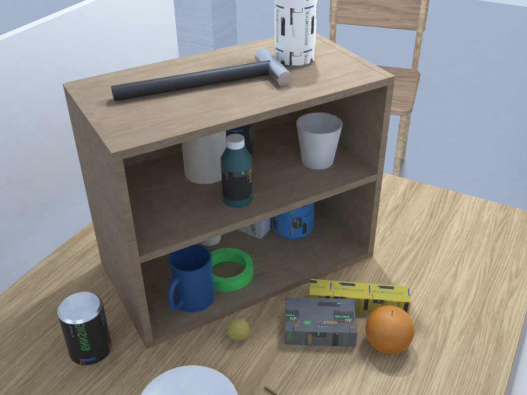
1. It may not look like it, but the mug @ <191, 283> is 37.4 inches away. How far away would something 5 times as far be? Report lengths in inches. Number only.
187
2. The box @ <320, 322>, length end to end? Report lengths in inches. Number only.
4.3
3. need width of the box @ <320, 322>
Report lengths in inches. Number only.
3
